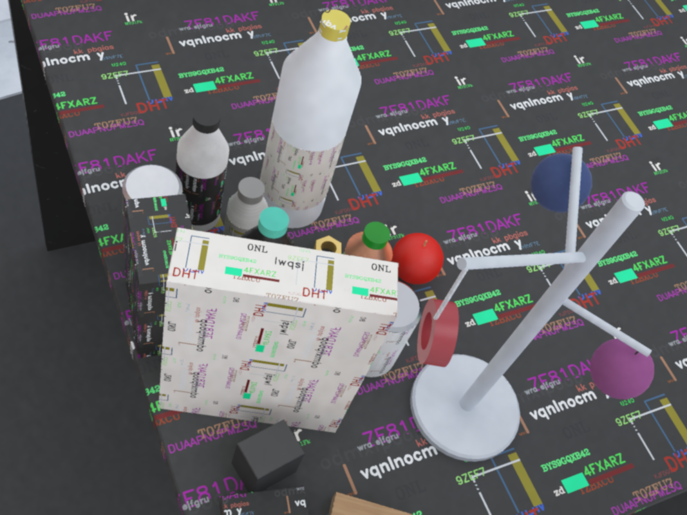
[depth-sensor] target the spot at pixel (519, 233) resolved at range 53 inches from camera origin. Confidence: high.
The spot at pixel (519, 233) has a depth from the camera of 53 inches.
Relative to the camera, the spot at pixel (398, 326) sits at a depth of 41.1 inches.
